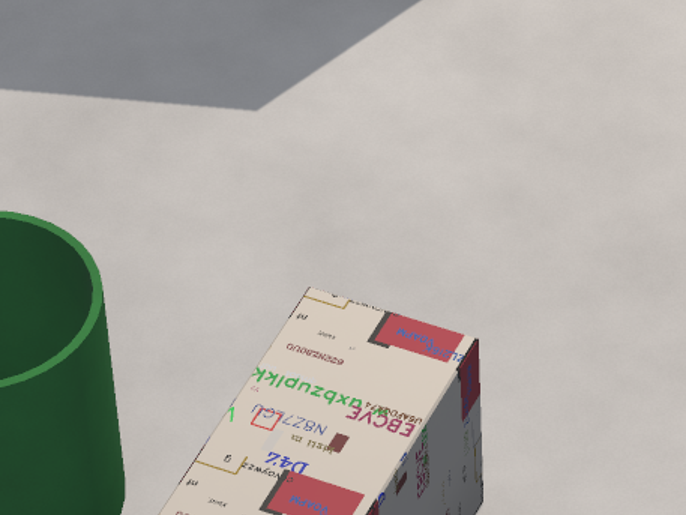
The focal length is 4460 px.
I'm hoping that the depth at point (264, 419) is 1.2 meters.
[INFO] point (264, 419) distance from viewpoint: 1.3 meters
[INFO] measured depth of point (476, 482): 1.4 meters
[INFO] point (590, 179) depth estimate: 1.5 meters
